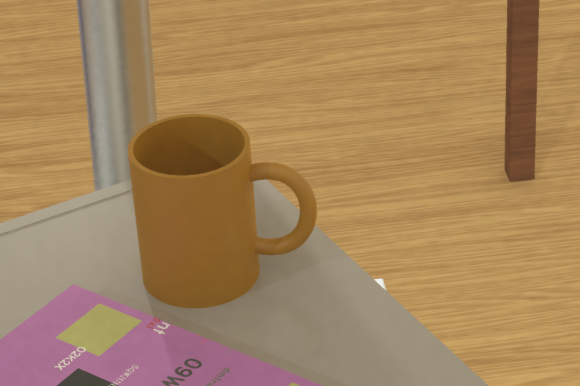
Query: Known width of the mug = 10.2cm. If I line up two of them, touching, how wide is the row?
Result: 20.4cm
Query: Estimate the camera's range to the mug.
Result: 99.2cm
